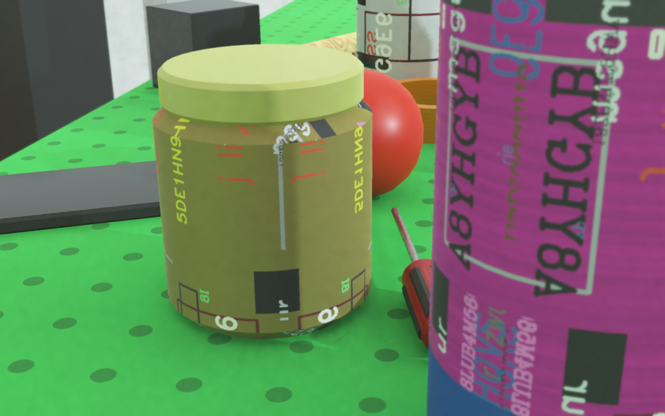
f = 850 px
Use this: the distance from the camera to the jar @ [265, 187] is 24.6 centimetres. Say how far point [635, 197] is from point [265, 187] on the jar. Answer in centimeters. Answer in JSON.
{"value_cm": 12.1}
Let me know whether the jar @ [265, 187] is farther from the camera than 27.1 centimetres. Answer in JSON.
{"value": false}
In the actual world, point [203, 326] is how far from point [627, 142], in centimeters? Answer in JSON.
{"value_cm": 16.7}
